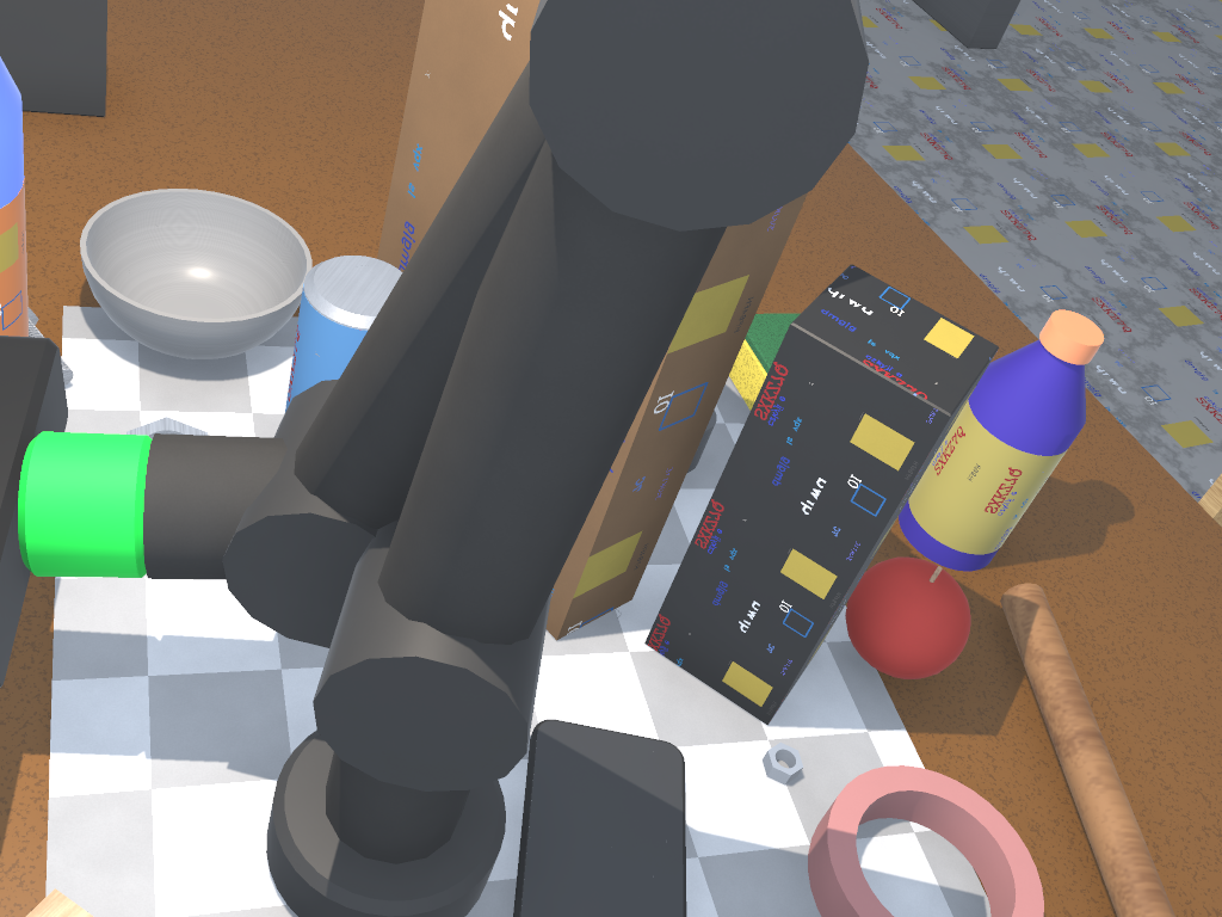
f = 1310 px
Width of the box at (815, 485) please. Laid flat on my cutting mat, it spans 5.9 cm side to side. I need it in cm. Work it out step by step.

Real span: about 5.9 cm (your figure)
There's nothing to calculate: the width is 5.9 cm.
